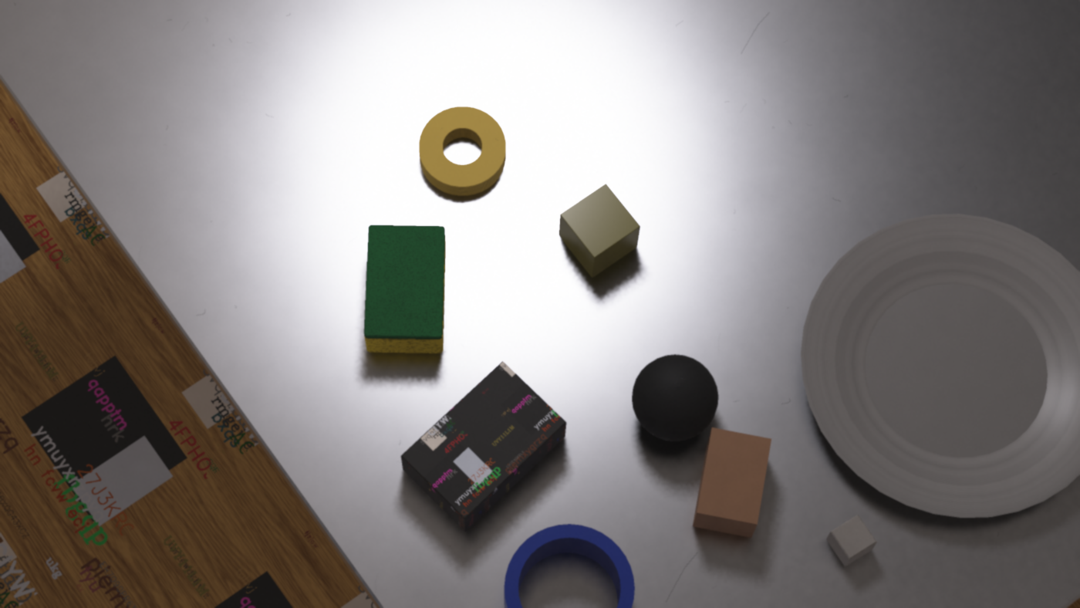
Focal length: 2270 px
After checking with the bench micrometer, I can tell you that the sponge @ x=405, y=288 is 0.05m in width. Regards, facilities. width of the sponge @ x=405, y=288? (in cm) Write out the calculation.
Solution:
Physical size ≈ 5.0 cm (given)
No estimate is needed, so the answer is 5.0 cm.
